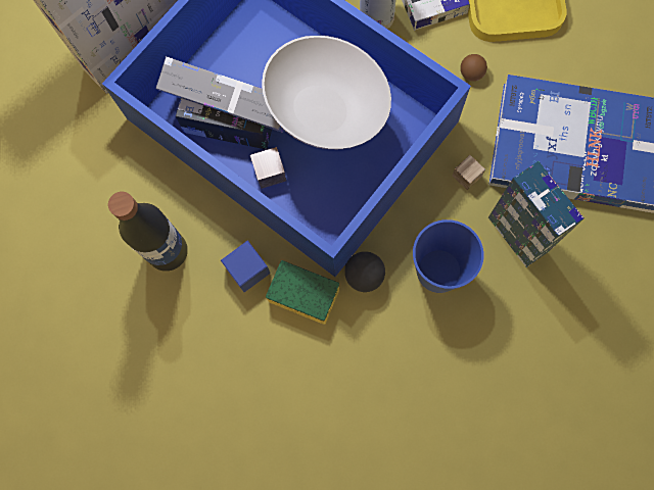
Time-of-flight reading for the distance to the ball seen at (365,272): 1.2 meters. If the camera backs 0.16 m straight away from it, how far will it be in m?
1.36 m.
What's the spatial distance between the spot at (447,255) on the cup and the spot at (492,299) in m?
About 0.102 m.
